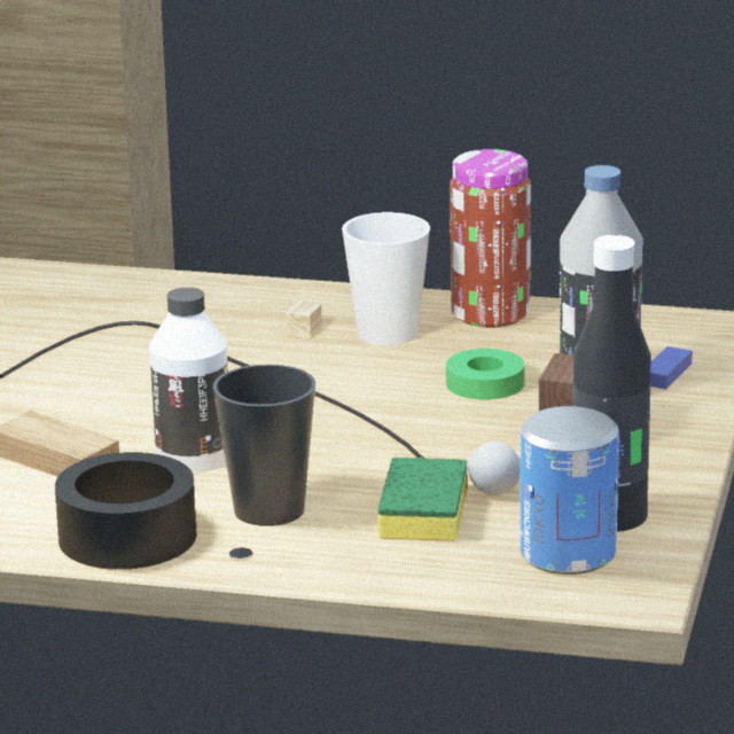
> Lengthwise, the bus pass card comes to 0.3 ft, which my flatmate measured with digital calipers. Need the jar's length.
0.5 ft.
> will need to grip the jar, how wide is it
0.2 ft.
